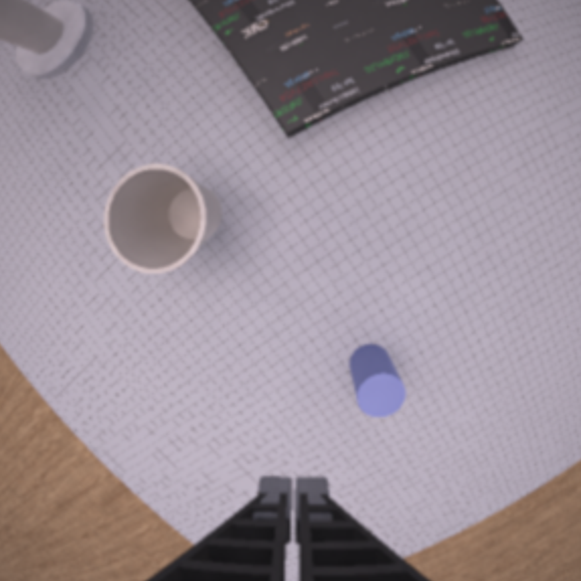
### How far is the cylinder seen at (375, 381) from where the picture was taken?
28.5 cm.

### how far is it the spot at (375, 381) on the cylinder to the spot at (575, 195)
28.8 cm.

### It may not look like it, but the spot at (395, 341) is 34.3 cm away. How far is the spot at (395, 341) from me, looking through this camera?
34.3 cm.

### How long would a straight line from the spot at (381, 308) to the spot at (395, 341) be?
3.6 cm.

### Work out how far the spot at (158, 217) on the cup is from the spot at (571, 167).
39.5 cm.

